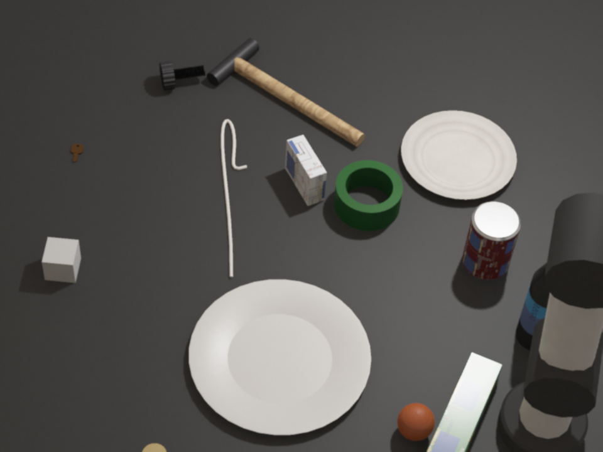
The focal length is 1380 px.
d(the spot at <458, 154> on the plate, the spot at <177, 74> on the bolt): 49 centimetres
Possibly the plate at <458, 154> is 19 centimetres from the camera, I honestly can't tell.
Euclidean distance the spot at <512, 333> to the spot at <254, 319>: 39 centimetres
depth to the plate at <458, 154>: 228 centimetres
